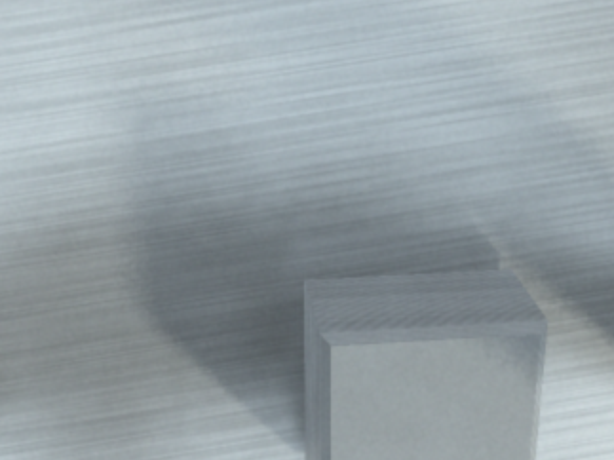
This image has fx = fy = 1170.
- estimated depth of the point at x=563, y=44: 0.125 metres
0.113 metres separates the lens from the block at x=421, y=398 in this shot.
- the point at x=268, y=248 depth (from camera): 0.121 metres
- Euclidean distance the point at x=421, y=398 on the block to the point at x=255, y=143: 0.03 metres
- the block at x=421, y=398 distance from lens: 0.113 metres
